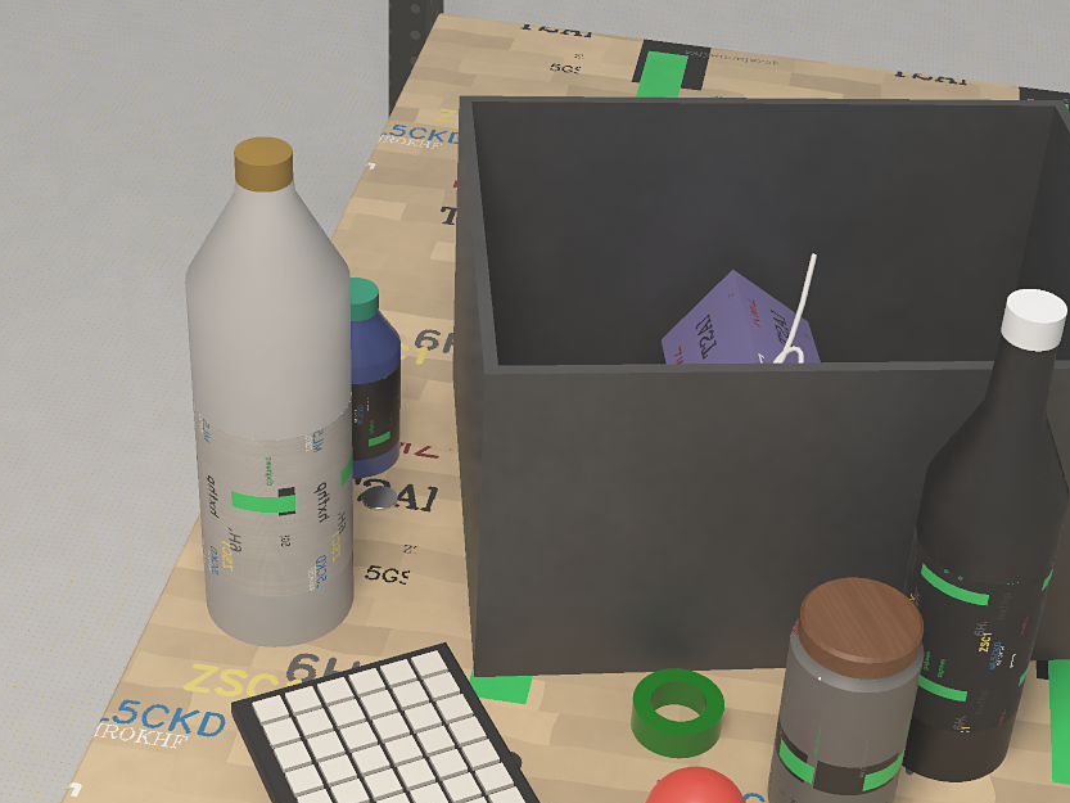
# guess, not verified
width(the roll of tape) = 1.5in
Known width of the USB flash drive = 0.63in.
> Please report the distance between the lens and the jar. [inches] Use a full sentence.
The camera is separated from the jar by 42.3in.
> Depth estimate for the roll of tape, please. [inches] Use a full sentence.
Seen from the camera, the roll of tape lies at a depth of 46.3in.
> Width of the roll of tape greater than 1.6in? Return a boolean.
True
